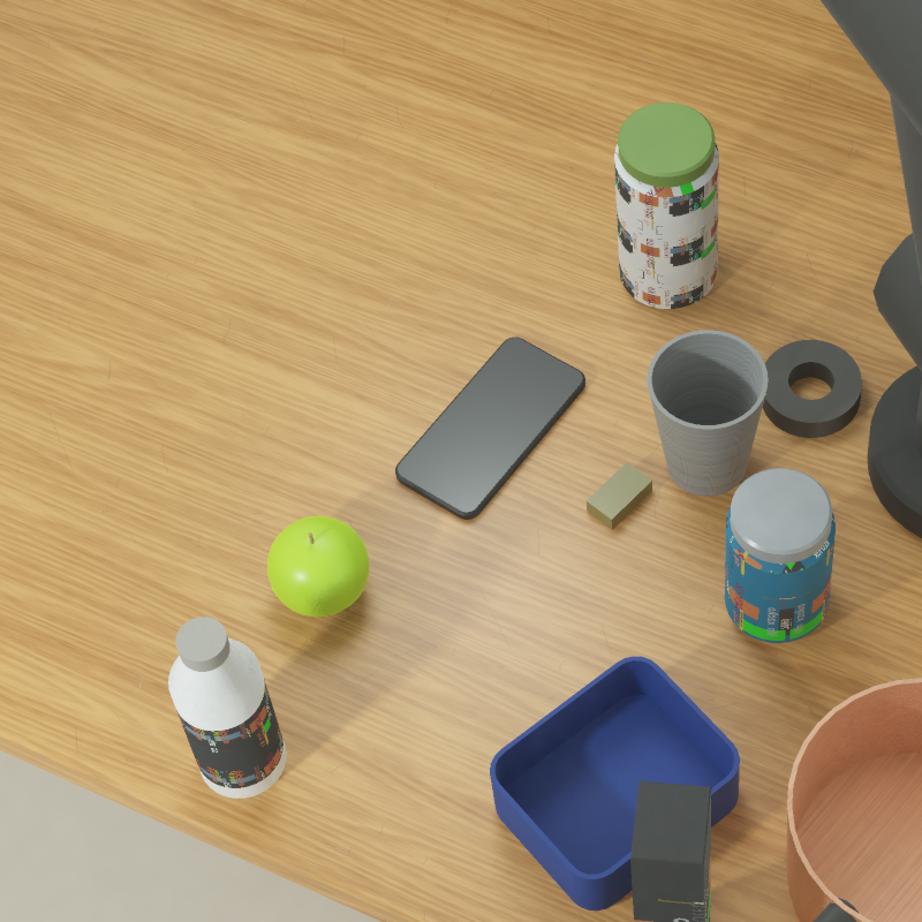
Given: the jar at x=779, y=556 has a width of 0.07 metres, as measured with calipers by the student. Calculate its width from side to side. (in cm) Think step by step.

Actual size ≈ 7.0 cm (from the question)
Answer: 7.0 cm
